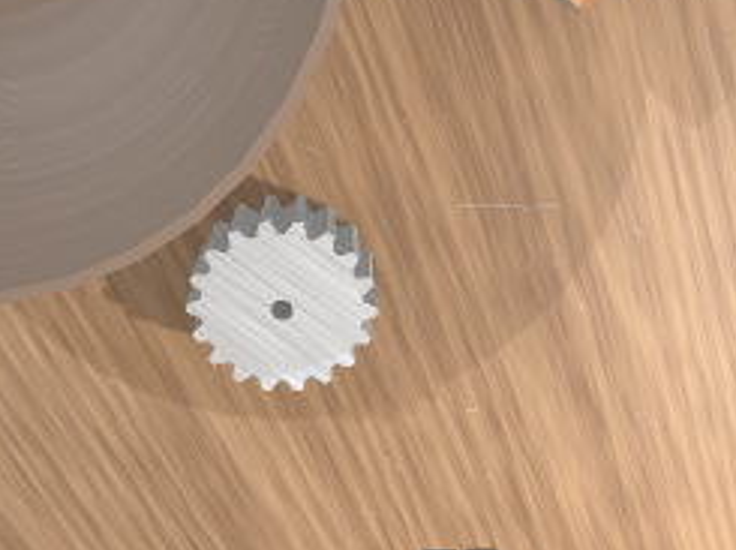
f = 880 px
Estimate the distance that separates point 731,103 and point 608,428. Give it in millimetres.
About 109 mm.
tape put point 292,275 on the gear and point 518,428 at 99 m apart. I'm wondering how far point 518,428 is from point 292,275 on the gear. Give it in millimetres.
99 m can't be right. It looks like about 99 mm.
